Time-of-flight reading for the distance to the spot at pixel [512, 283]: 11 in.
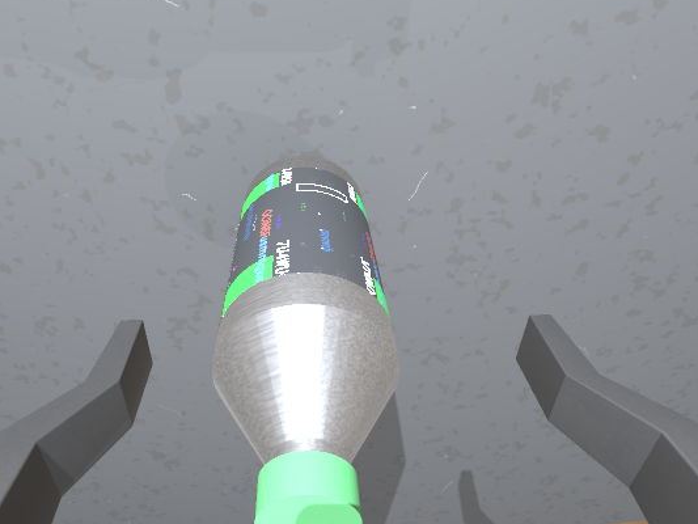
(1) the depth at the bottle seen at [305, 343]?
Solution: 5.3 in
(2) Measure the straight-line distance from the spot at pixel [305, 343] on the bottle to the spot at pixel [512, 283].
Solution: 6.9 in
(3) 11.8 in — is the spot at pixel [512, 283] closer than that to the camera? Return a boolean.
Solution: true
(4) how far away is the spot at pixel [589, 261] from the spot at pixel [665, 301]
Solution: 2.3 in
